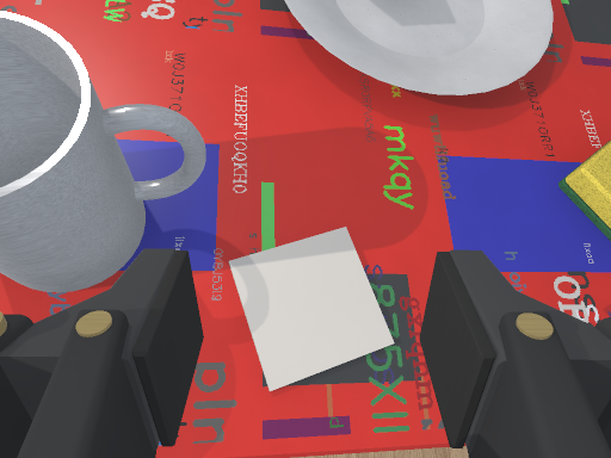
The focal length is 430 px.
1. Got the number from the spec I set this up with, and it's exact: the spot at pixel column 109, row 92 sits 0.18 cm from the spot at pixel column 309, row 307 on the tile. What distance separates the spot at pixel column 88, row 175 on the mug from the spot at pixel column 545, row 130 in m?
0.304 m.
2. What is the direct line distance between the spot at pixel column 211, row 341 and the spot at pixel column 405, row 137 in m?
0.18 m.
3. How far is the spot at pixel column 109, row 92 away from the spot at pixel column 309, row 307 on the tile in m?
I think there's been a mix-up: it looks like 0.181 m, not 0.18 cm.
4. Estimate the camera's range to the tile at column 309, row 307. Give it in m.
0.236 m.
